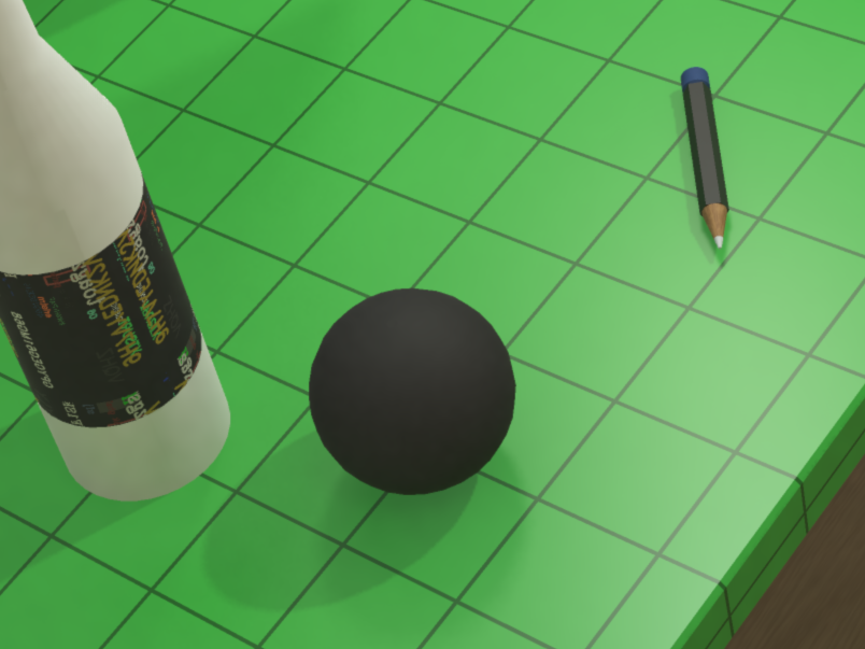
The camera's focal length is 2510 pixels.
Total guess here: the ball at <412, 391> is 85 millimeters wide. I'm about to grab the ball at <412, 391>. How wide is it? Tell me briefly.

The ball at <412, 391> measures 65 millimeters across.

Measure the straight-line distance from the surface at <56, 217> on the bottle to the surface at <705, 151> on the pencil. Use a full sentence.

The segment joining the surface at <56, 217> on the bottle and the surface at <705, 151> on the pencil has a length of 256 millimeters.

